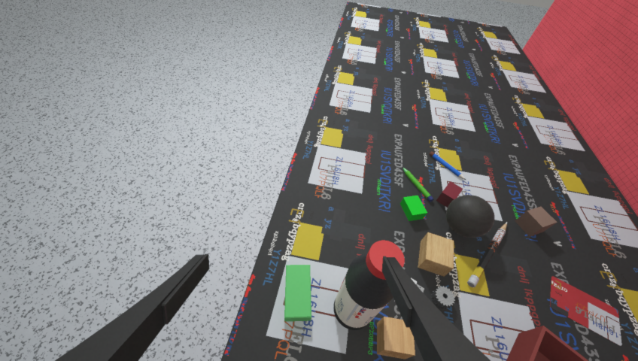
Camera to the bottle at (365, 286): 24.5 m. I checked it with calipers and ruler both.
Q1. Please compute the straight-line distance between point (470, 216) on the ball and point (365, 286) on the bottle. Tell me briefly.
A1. Straight line: 23.8 centimeters.

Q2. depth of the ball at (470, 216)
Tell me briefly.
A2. Around 39.5 centimeters.

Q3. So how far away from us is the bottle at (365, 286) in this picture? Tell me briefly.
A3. It looks closer to 24.5 centimeters, so I'd double-check that 24.5 m.

